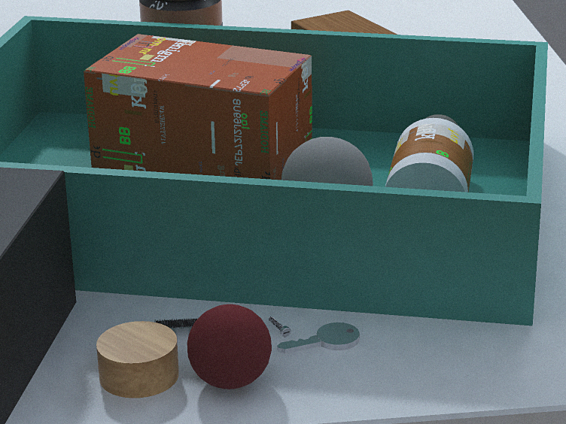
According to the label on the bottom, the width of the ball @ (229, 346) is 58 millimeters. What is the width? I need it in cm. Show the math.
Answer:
Real span = 5.8 cm (as stated)
So the width is 5.8 cm.
